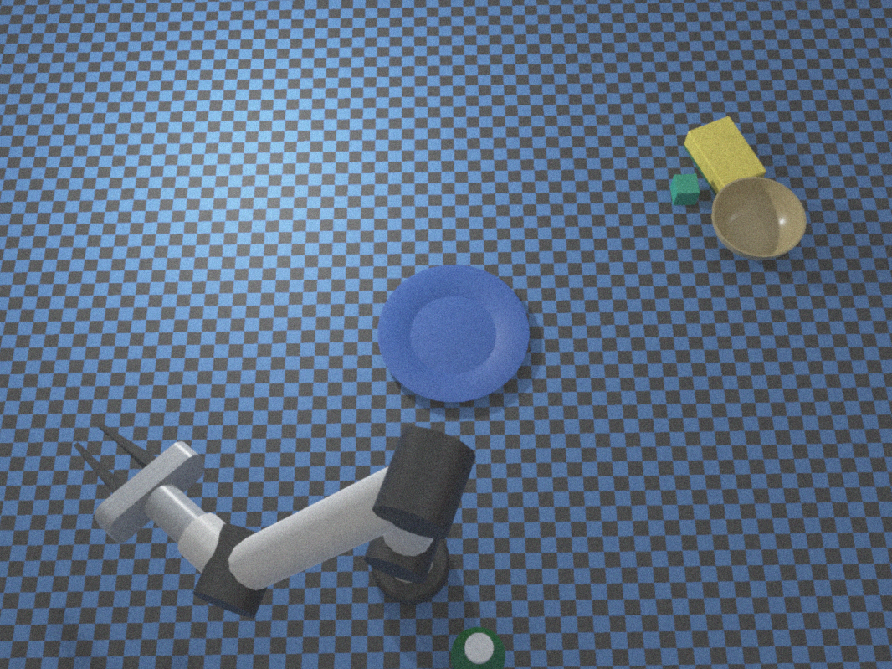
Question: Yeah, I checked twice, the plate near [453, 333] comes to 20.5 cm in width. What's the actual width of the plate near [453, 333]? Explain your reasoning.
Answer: Actual size ~ 20.5 cm (as stated)
Answer: 20.5 cm
